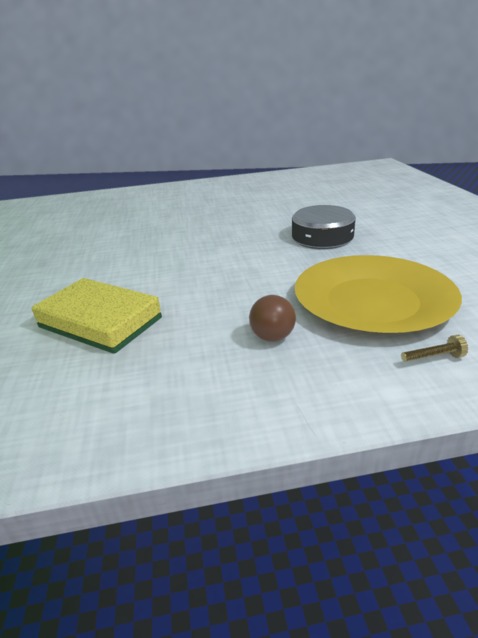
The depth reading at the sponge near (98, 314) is 41 centimeters.
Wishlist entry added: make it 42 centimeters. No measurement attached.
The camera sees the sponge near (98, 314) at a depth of 41 centimeters.
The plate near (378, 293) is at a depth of 45 centimeters.
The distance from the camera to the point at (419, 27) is 288 centimeters.
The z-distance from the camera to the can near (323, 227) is 54 centimeters.
